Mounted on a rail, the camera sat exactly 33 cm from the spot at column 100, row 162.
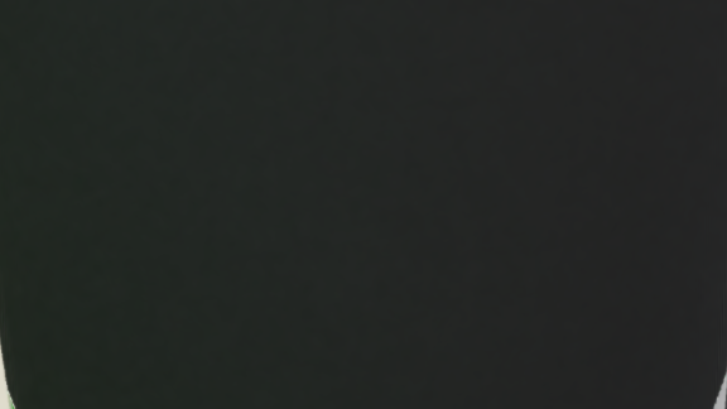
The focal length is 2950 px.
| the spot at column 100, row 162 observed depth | 33 cm |
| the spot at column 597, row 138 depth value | 33 cm |
